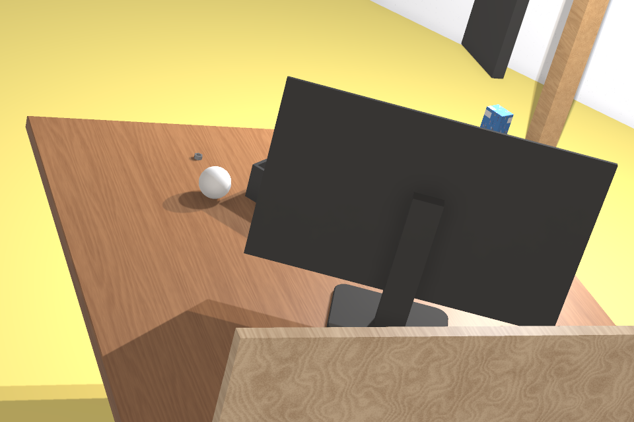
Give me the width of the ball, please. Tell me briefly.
0.2 feet or so.
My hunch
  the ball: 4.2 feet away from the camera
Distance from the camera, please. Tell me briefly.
8.9 feet.
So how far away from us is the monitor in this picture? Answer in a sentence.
The monitor sits about 7.7 feet away.
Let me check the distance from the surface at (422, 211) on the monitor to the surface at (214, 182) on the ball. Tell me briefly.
roughly 1.7 feet
